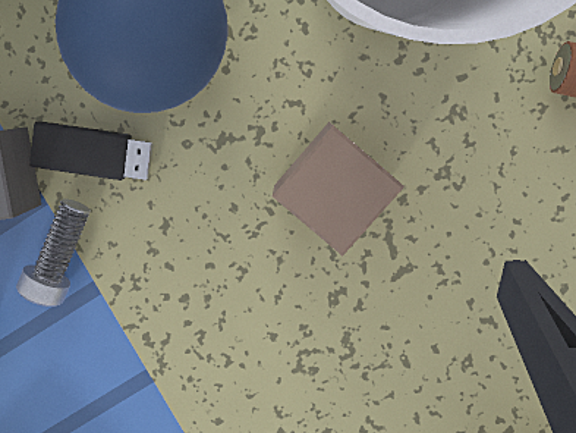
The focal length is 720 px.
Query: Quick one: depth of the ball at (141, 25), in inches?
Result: 8.2
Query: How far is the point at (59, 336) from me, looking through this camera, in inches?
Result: 11.2
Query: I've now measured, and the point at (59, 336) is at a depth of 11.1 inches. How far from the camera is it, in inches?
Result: 11.1
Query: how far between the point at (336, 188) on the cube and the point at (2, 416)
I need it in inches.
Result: 6.5
